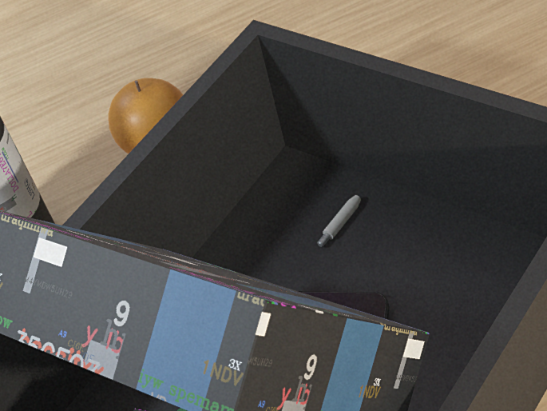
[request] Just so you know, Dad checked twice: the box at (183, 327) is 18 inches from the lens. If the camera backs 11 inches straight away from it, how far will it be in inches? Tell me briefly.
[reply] That would be 29 inches.
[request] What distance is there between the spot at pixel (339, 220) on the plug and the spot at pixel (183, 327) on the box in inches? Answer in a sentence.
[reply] Taking depth into account, the spot at pixel (339, 220) on the plug and the spot at pixel (183, 327) on the box are 12 inches apart.
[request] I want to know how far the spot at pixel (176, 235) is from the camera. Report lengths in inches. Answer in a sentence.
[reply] Seen from the camera, the spot at pixel (176, 235) lies at a depth of 29 inches.
